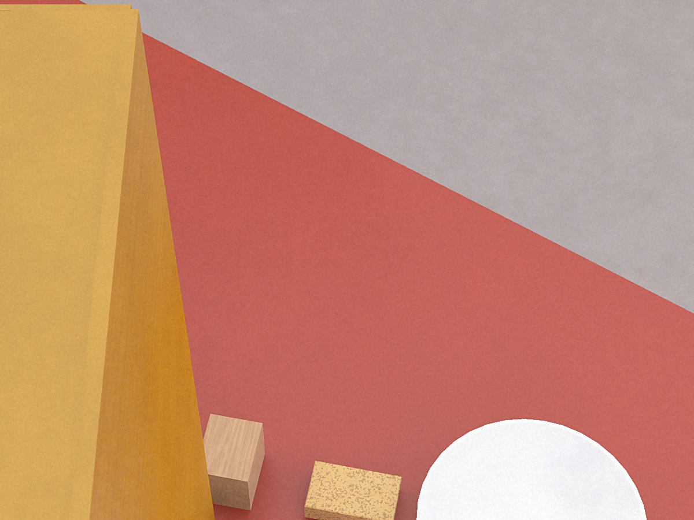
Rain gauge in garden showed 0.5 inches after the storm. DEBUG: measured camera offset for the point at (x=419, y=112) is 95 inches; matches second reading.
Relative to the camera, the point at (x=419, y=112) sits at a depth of 95 inches.
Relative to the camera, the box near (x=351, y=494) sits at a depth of 46.3 inches.
